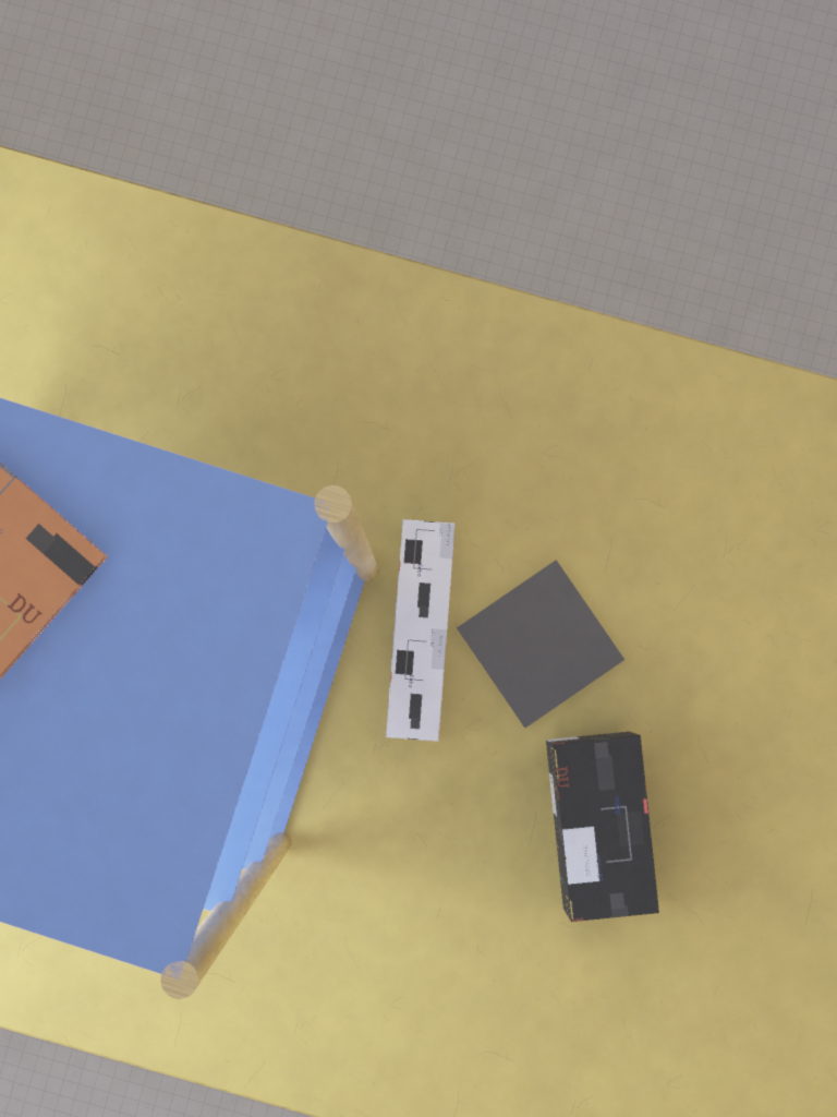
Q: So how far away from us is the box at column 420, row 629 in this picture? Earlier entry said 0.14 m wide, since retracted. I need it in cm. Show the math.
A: Real span ≈ 4.3 cm
Opposite edges: (395, 628), (446, 632)
Span in pixels = sqrt((446 - 395)^2 + (632 - 628)^2) = 51 px
Focal length ≈ 1910 px
Depth = focal length * real span / span in pixels = 1910 * 4.3 / 51 = 161.0 cm
